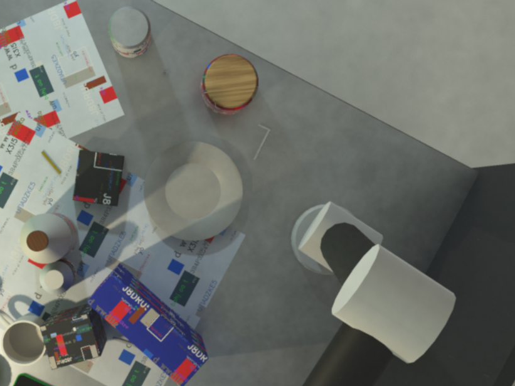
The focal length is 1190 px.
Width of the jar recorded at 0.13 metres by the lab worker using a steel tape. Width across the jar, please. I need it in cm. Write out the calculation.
True span = 13.0 cm, as given
No estimate is needed, so the answer is 13.0 cm.
